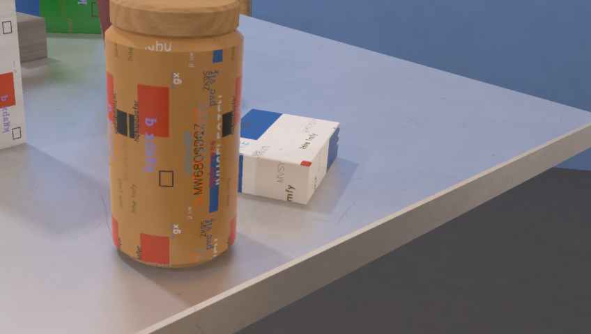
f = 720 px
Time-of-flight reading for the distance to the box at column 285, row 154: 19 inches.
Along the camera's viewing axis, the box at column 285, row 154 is 19 inches out.
